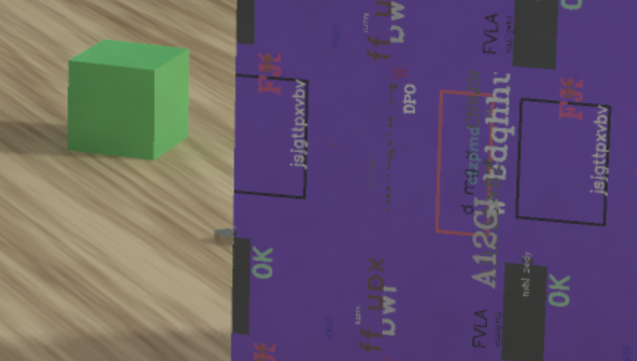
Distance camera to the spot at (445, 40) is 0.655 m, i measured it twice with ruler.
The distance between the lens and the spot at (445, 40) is 0.655 m.
